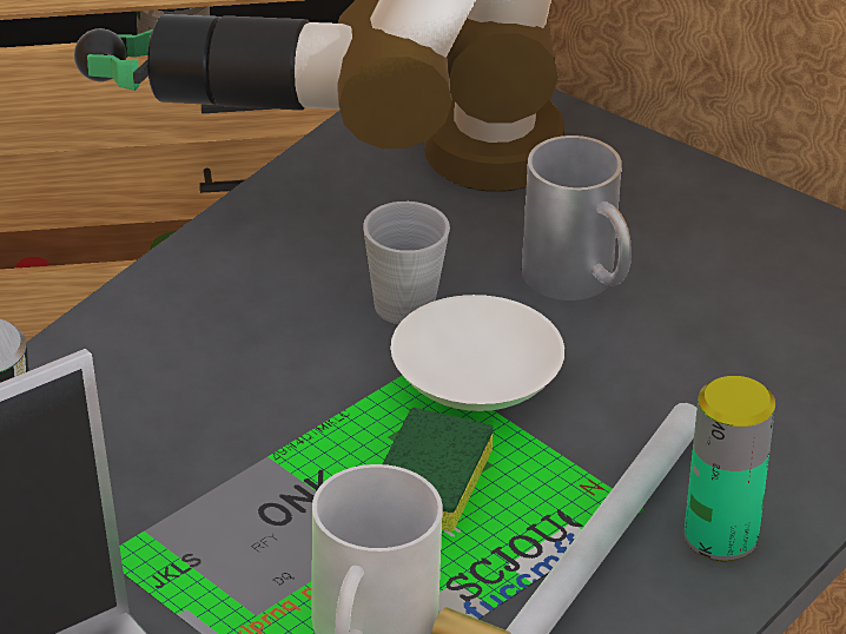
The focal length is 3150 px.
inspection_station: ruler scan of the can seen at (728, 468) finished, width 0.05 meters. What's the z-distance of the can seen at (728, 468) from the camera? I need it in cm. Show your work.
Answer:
Physical size ≈ 5.0 cm (given)
Endpoints: (691, 464), (766, 472)
Size in the image = √((766 − 691)² + (472 − 464)²) = 75 px
Distance from the camera = focal length × physical size / size in the image = 3150 × 5.0 / 75 = 210.0 cm
